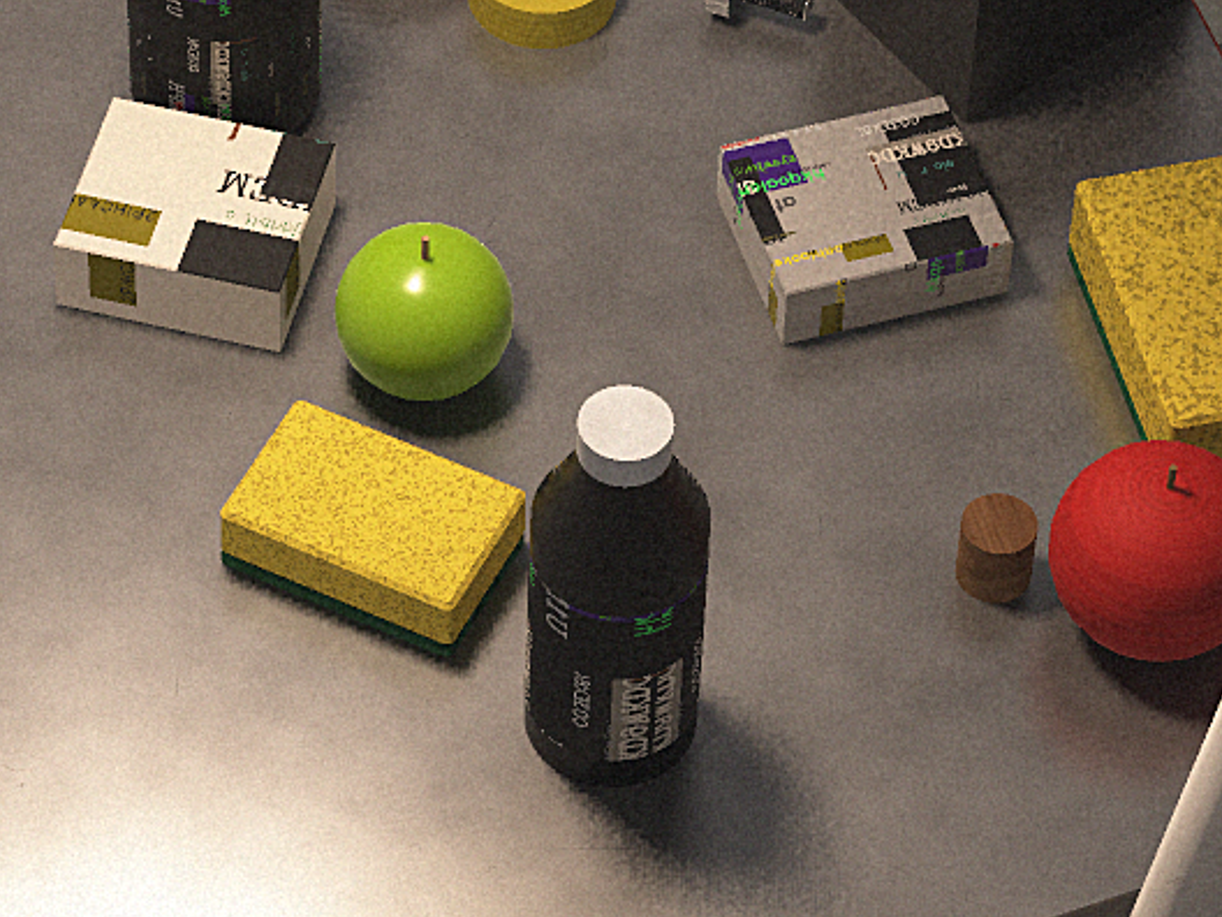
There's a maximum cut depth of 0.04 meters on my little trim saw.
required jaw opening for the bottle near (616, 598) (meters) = 0.06
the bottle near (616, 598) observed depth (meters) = 2.02
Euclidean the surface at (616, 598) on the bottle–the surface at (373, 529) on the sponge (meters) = 0.13
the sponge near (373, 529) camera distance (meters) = 2.13
